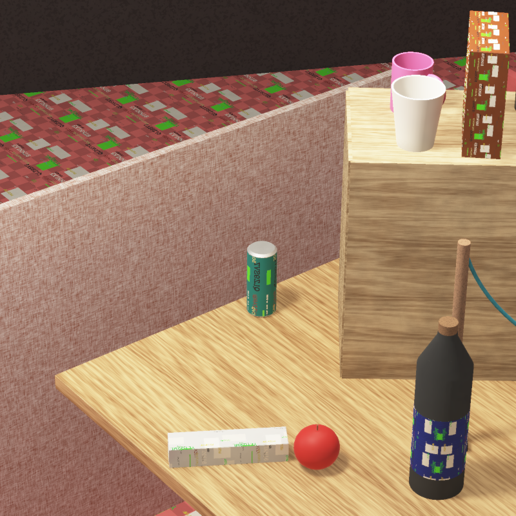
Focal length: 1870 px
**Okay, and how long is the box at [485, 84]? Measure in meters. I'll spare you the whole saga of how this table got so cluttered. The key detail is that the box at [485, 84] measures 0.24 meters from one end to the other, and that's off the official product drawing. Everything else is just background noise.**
0.24

